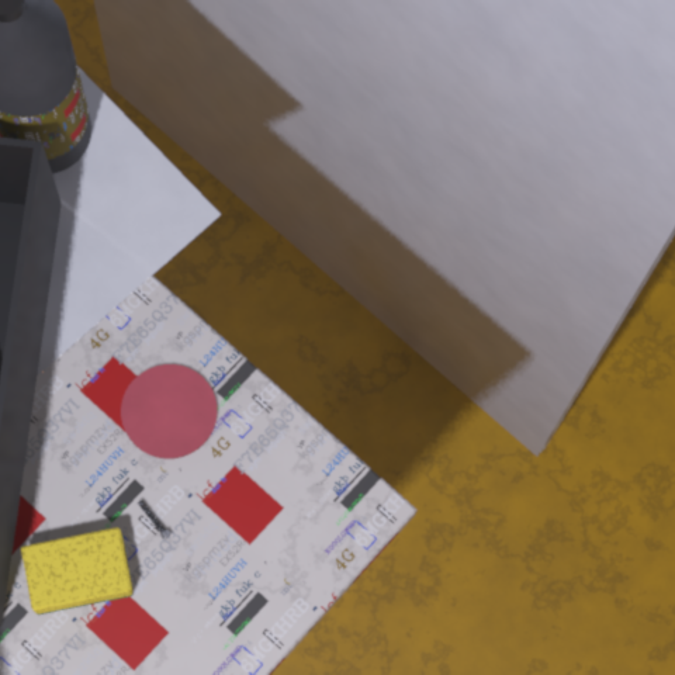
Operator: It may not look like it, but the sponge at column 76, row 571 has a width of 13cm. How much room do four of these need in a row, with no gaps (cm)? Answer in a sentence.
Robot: That would be 52cm.
